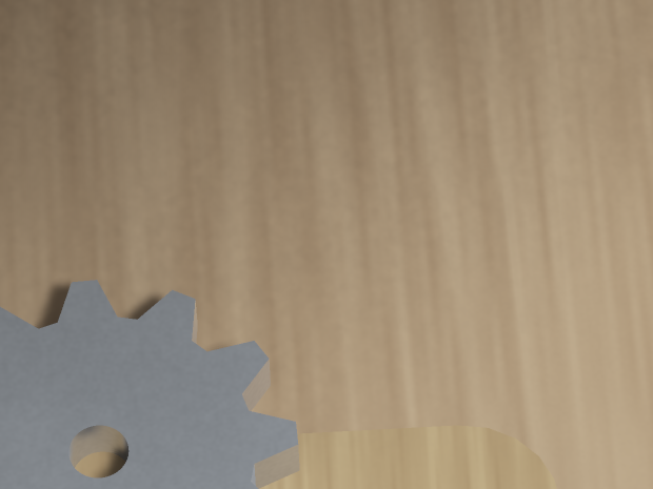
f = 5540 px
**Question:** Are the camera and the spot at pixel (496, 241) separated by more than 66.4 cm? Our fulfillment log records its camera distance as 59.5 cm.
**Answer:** No.

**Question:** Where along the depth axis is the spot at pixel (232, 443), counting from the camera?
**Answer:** The depth is 57.6 cm.

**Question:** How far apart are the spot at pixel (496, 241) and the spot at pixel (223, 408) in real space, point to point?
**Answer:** 3.8 cm

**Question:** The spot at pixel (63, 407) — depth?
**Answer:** Depth: 57.9 cm.

